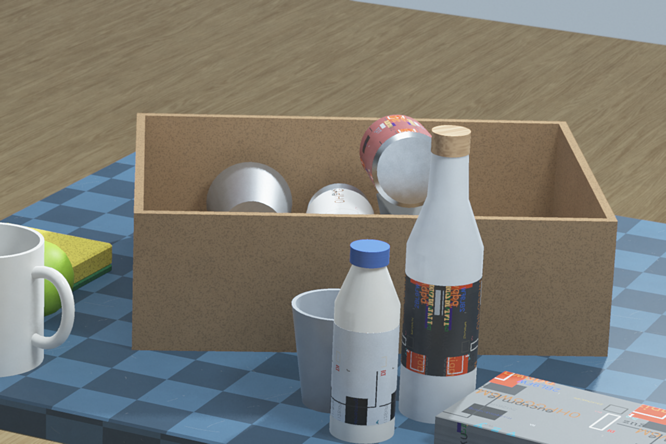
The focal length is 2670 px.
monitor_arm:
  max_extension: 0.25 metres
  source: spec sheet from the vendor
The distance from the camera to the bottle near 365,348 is 2 metres.
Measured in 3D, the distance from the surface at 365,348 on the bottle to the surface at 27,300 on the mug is 0.3 metres.
